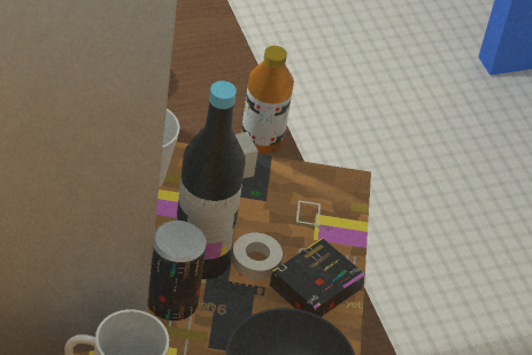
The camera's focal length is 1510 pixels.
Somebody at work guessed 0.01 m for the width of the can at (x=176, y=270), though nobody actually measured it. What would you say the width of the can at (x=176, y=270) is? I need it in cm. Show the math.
Distance from the camera ≈ 183.2 cm
Opposite edges: (150, 268), (201, 273)
Apparent span = sqrt((201 - 150)^2 + (273 - 268)^2) = 51 px
Actual span = distance from the camera * apparent span / focal length = 183.2 * 51 / 1510 = 6.2 cm
